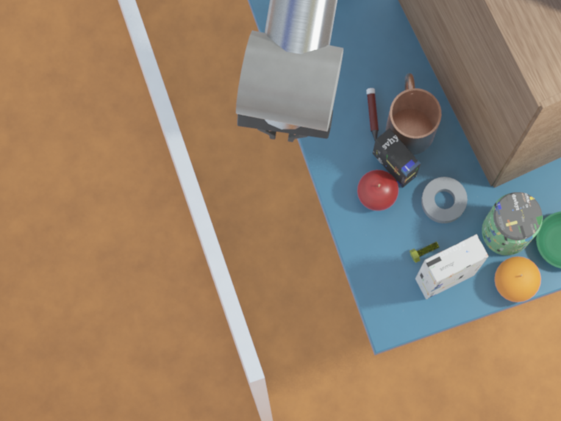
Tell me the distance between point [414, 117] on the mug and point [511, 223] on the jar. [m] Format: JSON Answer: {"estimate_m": 0.27}
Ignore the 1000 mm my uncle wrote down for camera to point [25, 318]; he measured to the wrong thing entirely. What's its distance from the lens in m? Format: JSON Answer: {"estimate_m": 3.08}
